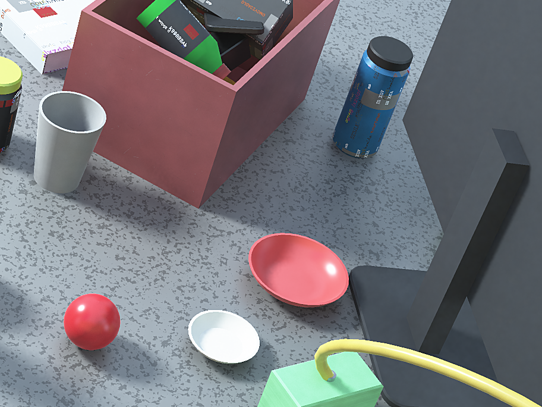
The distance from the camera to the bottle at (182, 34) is 1.8 meters.
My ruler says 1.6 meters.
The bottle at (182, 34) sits 1.6 meters from the camera.
